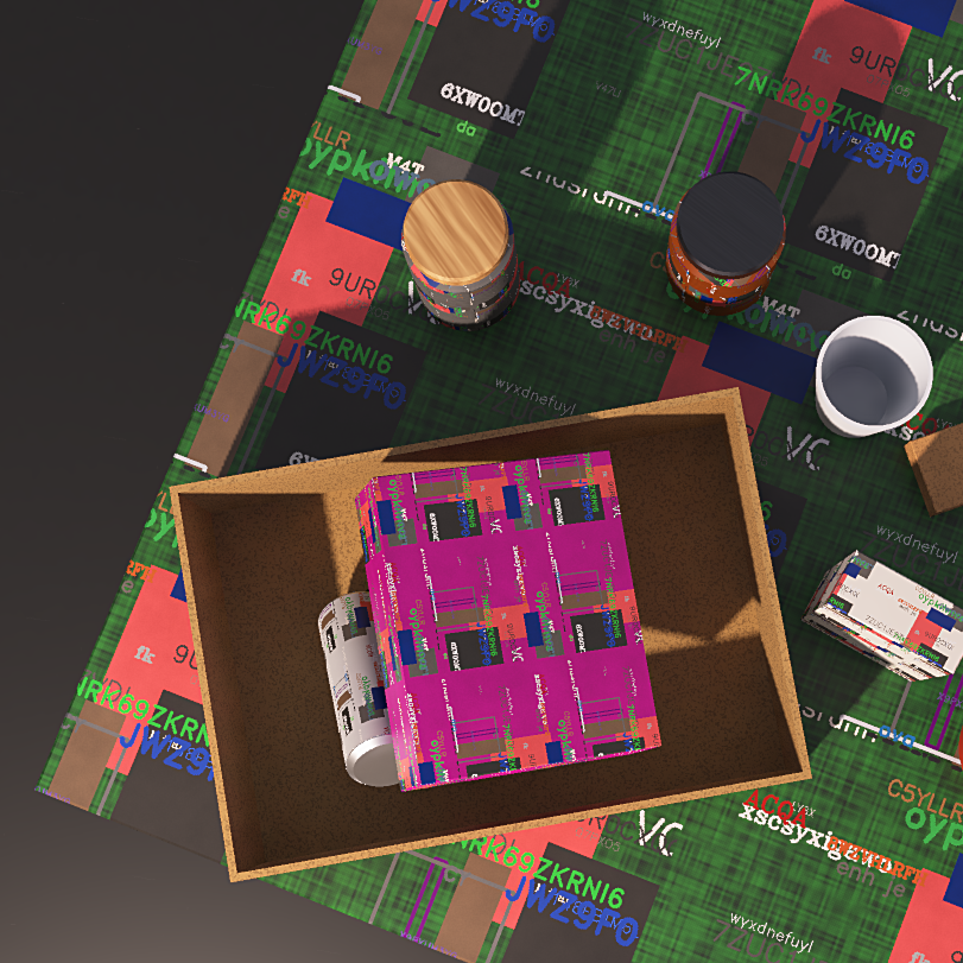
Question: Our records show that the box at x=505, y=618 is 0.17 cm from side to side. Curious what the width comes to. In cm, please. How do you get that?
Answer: 0.17 cm can't be right, so I'll go by the picture.
Depth ≈ 129.1 cm
Edge pixels: (376, 636), (634, 593)
Size in the image = √((634 - 376)² + (636 - 593)²) = 262 px
Focal length ≈ 2020 px
Real size = depth · size in the image / focal length = 129.1 · 262 / 2020 = 16.7 cm
